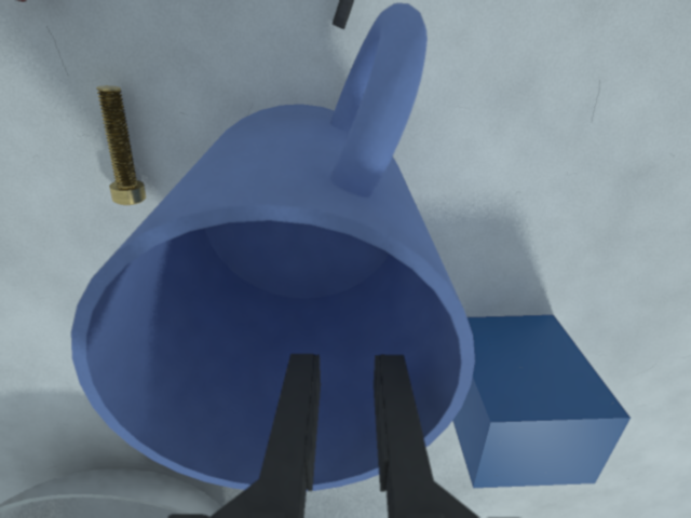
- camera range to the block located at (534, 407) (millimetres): 159
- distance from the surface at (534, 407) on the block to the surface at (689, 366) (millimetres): 142
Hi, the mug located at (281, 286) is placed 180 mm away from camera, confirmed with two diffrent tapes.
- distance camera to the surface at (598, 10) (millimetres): 132
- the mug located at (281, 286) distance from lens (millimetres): 180
